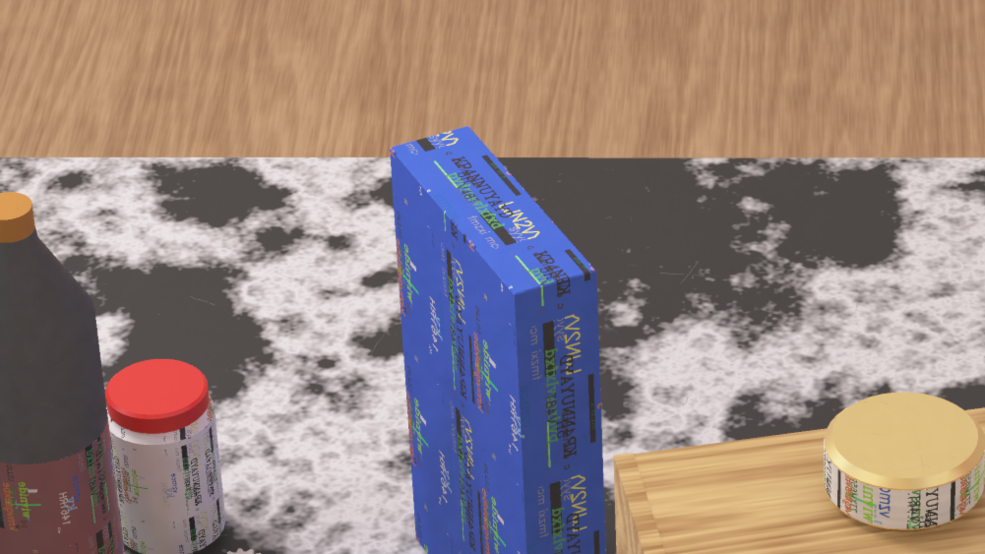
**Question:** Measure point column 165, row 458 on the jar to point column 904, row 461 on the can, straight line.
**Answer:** 0.62 m

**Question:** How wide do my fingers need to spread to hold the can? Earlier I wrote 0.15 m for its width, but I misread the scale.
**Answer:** 0.08 m

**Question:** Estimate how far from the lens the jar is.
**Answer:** 2.61 m

